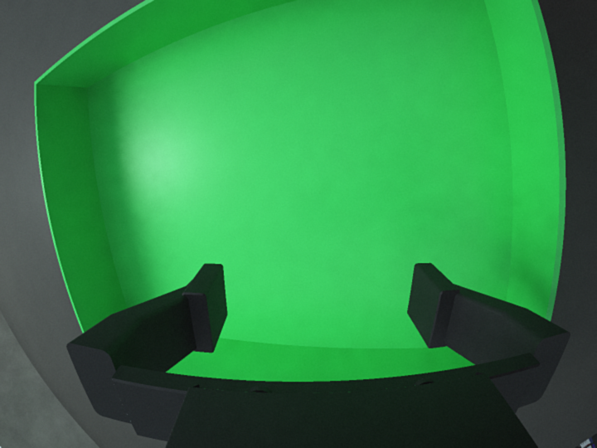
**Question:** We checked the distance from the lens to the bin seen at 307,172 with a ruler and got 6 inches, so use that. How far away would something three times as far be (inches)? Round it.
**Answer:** 18

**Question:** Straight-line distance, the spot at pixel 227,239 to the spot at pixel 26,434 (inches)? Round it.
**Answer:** 22

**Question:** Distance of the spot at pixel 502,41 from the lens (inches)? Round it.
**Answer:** 4

